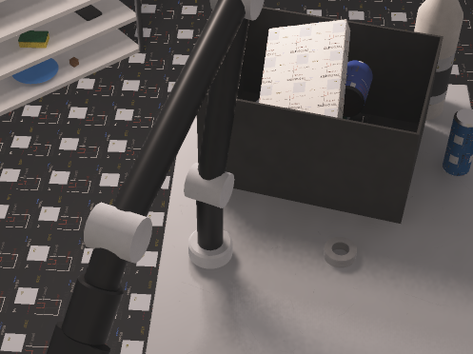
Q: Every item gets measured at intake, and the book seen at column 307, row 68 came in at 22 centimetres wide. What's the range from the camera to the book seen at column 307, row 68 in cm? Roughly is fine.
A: approx. 229 centimetres
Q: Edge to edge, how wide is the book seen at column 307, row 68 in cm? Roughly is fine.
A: 22 centimetres
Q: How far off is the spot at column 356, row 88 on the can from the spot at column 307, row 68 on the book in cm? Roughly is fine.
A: approx. 13 centimetres
